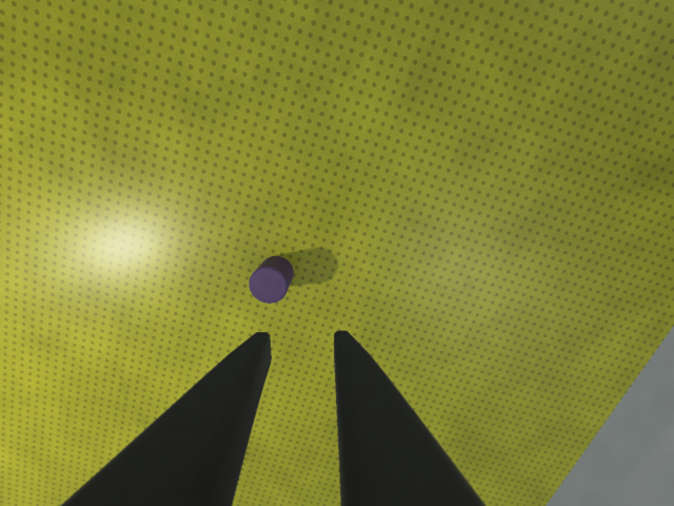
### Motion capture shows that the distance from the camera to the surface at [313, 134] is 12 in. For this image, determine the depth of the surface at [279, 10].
10.8 in

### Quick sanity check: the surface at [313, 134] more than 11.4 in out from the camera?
yes

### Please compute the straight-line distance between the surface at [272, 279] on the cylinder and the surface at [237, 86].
8 in

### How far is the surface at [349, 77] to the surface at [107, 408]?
21.1 in

